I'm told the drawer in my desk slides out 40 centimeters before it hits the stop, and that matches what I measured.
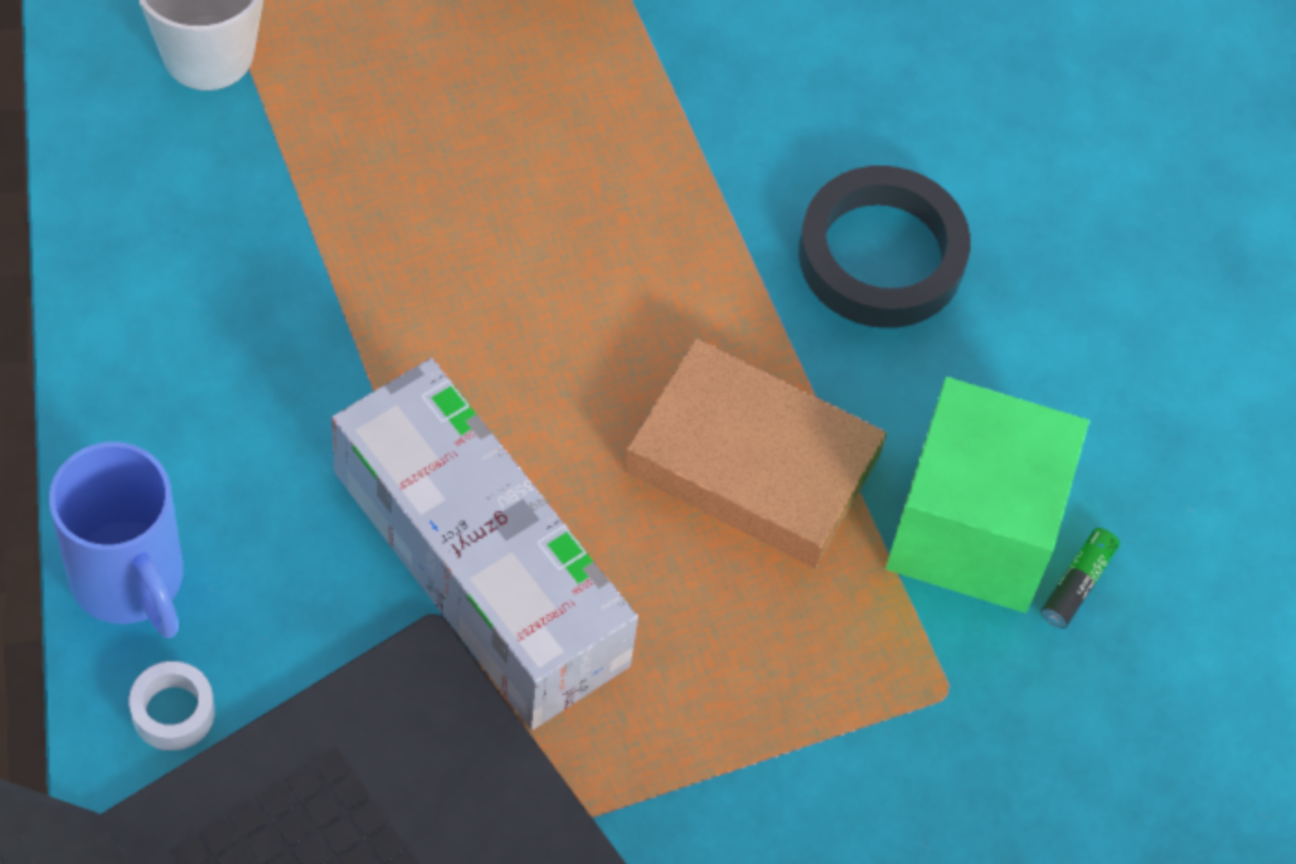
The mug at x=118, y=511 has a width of 7 centimeters.
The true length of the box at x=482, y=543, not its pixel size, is 22 centimeters.
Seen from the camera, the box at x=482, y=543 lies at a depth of 169 centimeters.
